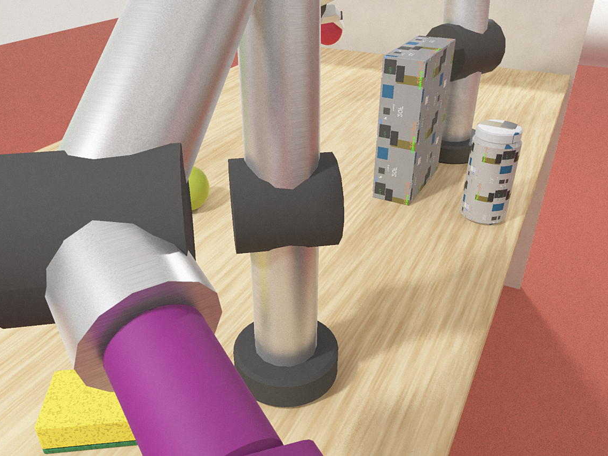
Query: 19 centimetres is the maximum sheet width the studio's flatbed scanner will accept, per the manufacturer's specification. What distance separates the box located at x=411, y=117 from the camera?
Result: 80.7 centimetres
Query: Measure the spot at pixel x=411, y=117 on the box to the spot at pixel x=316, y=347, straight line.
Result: 41 centimetres
